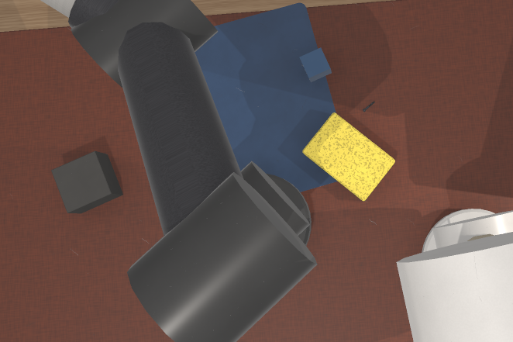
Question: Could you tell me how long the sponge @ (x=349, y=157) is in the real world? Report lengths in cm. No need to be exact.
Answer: About 11 centimetres

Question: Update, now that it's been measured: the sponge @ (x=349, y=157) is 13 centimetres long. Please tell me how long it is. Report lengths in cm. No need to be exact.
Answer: 13 centimetres

